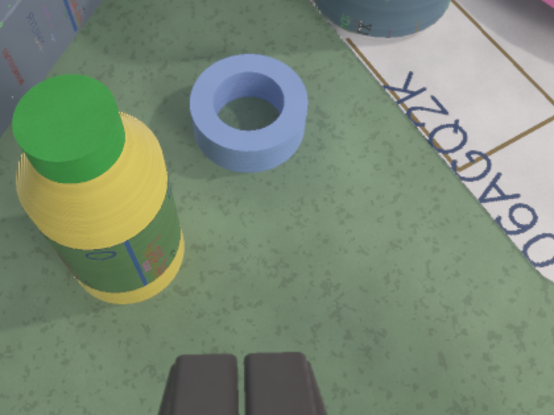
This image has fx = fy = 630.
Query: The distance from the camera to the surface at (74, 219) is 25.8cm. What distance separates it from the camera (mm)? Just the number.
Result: 258
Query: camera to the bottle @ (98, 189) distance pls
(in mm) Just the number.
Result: 252
